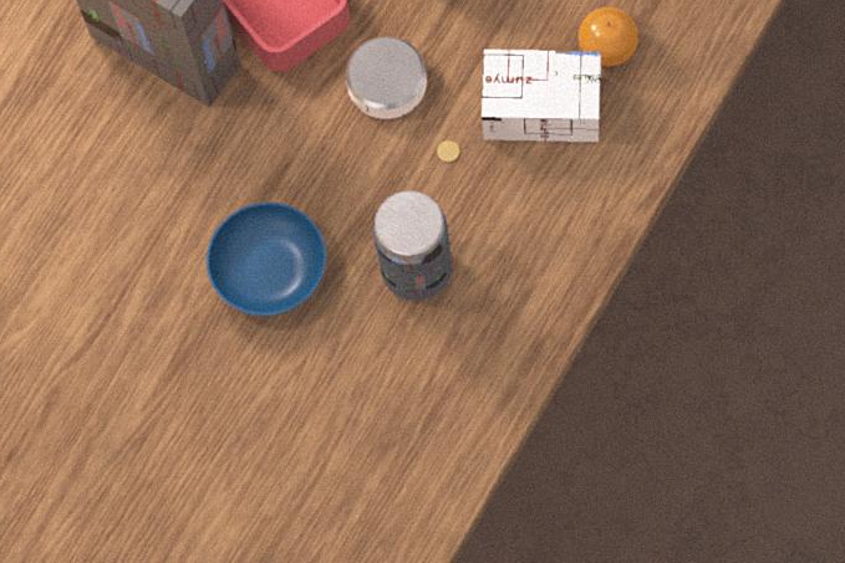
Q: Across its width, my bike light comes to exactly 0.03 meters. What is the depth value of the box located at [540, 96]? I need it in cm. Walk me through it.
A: Real size ≈ 12.1 cm
Edge pixels: (483, 94), (599, 96)
Size in pixels = sqrt((599 - 483)^2 + (96 - 94)^2) = 116 px
Focal length ≈ 2770 px
Depth = focal length * real size / size in pixels = 2770 * 12.1 / 116 = 288.9 cm
